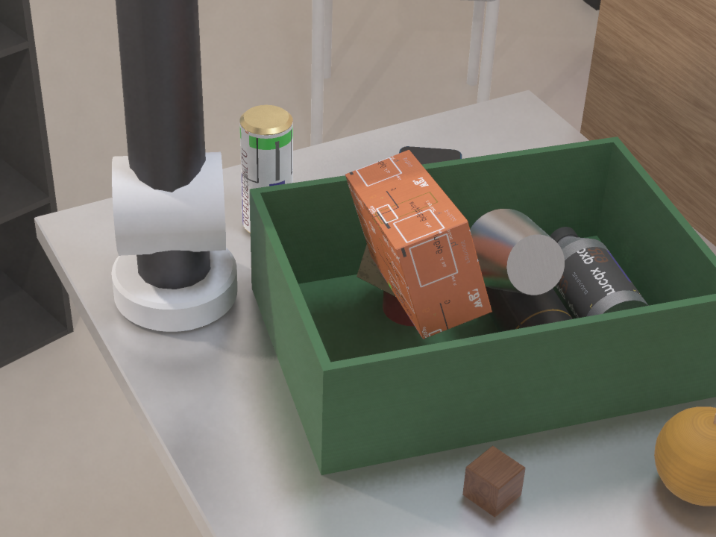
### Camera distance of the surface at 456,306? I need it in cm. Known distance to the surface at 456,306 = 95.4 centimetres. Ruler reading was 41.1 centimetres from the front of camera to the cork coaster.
95.4 centimetres

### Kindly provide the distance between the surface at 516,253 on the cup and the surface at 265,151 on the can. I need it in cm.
26.8 centimetres

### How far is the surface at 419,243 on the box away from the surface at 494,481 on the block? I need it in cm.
17.8 centimetres

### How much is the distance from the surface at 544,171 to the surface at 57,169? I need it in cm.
170.7 centimetres

